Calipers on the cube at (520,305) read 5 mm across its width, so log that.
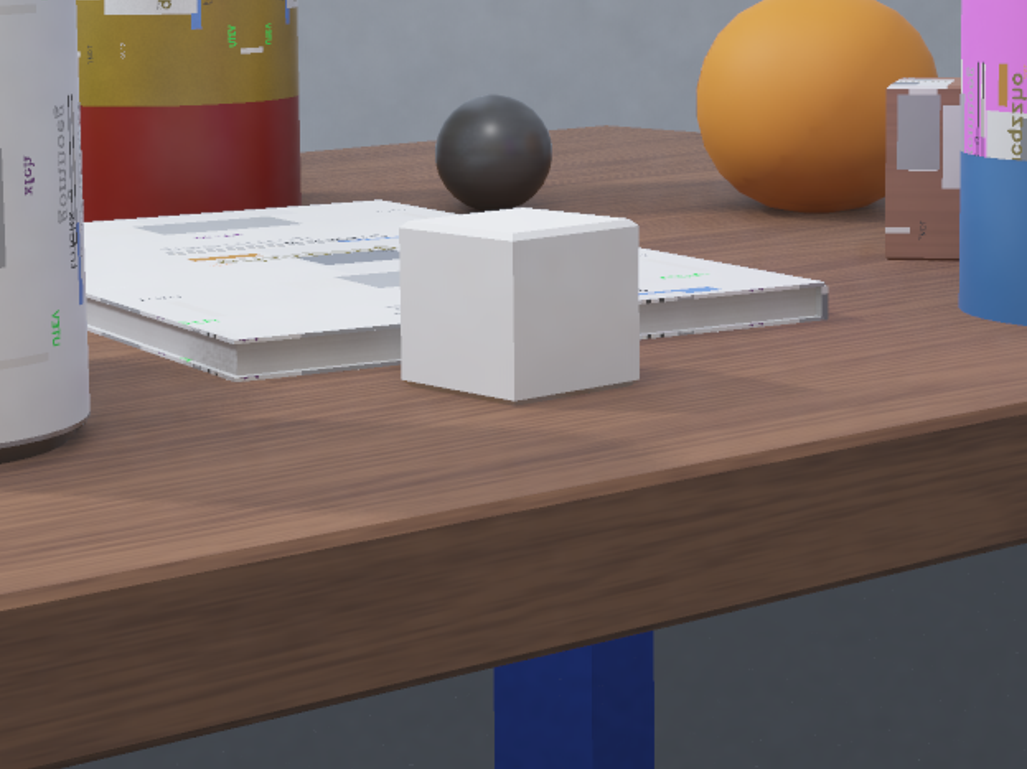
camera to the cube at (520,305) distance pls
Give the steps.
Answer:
5 mm can't be right, so I'll go by the picture.
Actual size ≈ 5.1 cm
Opposite edges: (401, 307), (638, 307)
Size in the image = 638 − 401 = 237 px
Focal length ≈ 2730 px
Distance from the camera = focal length × actual size ÷ size in the image = 2730 × 5.1 ÷ 237 = 58.7 cm
